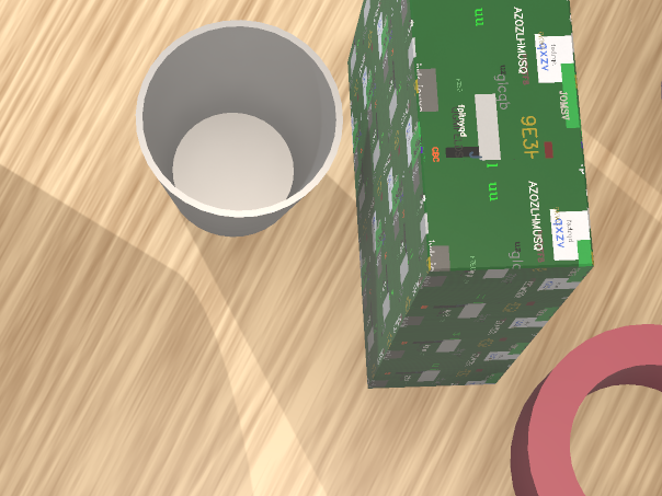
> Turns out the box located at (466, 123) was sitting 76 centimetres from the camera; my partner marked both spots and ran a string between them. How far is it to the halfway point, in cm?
38
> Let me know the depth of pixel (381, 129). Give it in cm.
87.3
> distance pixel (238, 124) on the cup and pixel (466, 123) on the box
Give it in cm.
24.8
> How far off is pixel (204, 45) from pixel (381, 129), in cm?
10.2
